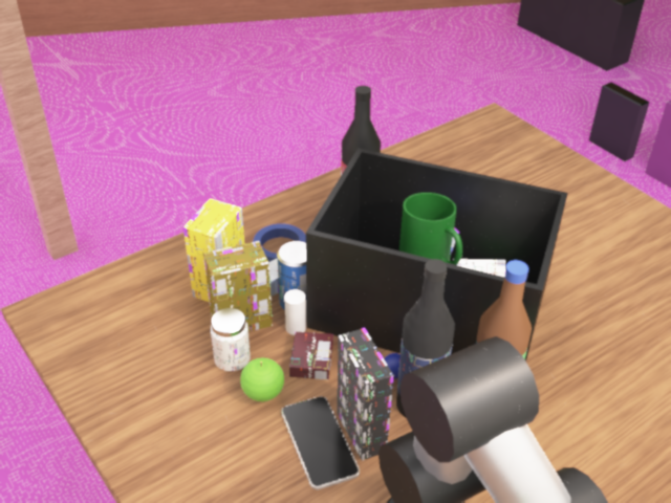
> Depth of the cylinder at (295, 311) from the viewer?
1444 mm.
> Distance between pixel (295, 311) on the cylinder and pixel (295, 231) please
261 mm.
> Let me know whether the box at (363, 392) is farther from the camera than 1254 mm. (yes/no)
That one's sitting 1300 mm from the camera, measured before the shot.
Yes.
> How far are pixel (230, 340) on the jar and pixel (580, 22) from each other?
3143 mm.
